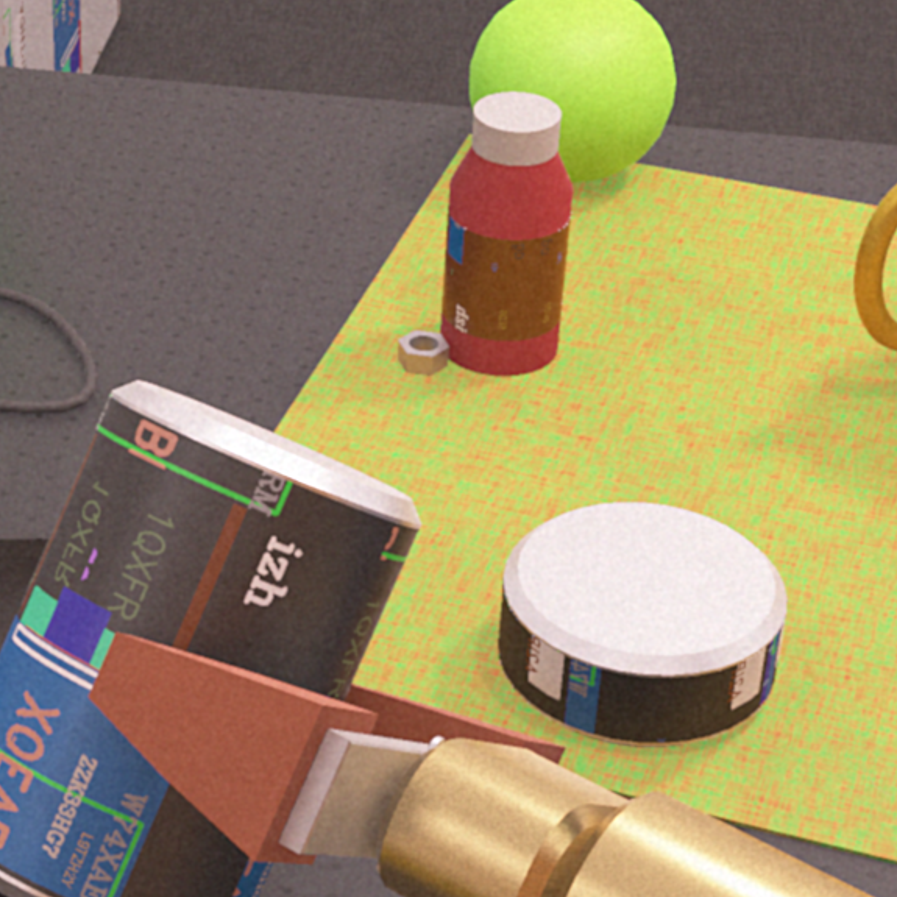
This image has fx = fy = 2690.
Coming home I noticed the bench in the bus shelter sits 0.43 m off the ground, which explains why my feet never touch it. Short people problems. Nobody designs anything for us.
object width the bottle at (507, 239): 0.04 m.
